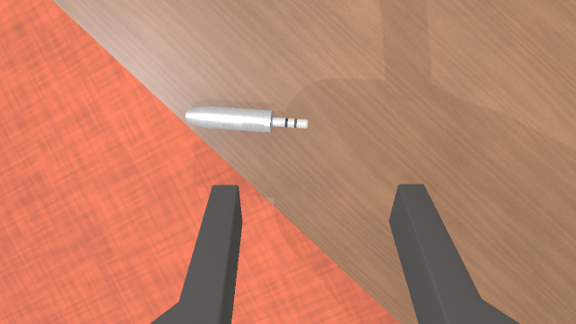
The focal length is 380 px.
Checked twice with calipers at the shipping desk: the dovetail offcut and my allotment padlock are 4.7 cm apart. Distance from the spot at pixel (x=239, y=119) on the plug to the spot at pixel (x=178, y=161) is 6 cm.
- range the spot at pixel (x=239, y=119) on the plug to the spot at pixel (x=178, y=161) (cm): 6
